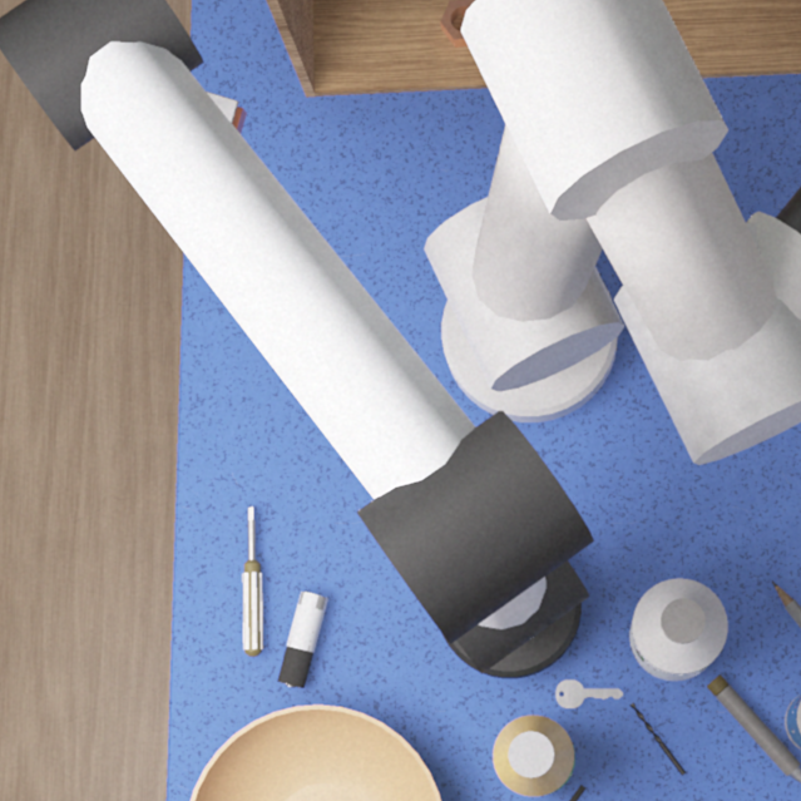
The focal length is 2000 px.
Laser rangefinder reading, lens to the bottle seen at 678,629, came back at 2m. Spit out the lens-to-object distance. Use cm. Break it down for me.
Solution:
Distance ≈ 200.0 cm (your figure)
No estimate is needed, so the answer is 200.0 cm.
